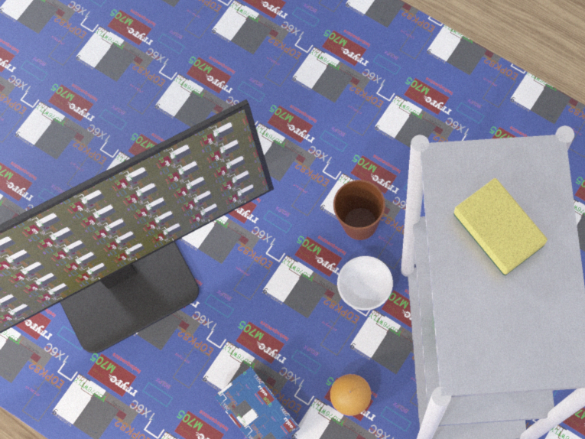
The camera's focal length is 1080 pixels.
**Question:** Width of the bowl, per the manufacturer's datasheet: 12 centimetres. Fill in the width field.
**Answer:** 12 centimetres

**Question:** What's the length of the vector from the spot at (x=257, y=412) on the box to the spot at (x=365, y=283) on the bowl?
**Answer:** 38 centimetres

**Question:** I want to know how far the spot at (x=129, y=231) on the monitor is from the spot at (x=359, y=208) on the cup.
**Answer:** 56 centimetres

